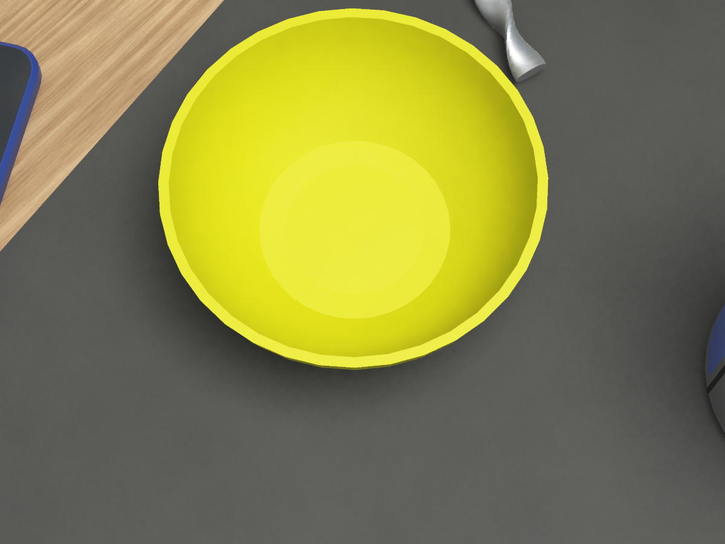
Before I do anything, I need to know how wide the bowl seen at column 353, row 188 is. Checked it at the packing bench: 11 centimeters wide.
11 centimeters.
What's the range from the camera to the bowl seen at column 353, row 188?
Approx. 46.7 centimeters.
